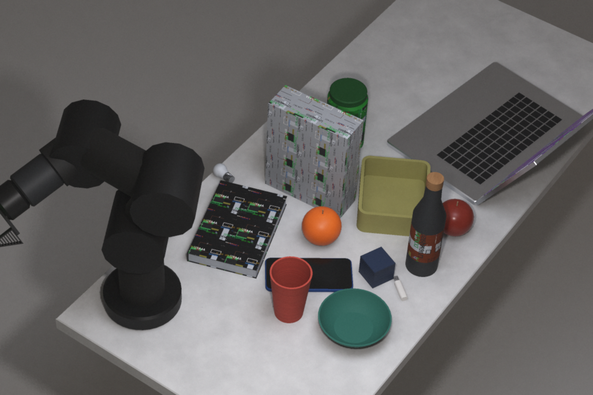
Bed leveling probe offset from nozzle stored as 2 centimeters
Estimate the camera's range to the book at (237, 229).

Looks like 270 centimeters.

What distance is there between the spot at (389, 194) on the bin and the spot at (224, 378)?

54 centimeters or so.

